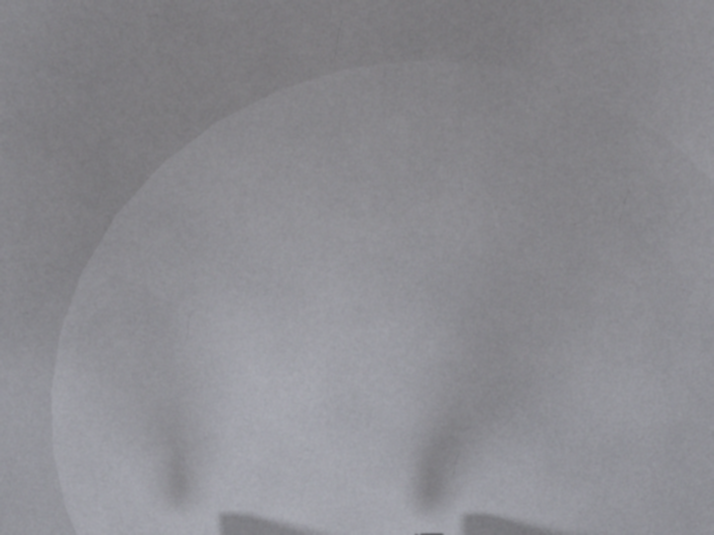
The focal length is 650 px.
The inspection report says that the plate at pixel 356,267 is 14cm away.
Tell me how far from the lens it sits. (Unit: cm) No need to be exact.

14

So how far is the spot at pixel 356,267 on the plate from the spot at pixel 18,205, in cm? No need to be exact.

7

